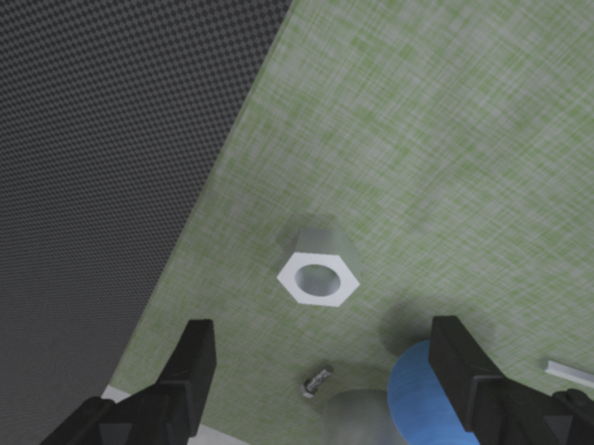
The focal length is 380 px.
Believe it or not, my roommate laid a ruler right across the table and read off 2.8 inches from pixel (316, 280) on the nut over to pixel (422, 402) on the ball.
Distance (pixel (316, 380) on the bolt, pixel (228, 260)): 4.1 inches
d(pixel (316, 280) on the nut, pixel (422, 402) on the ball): 2.8 inches
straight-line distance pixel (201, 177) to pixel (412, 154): 45.8 inches
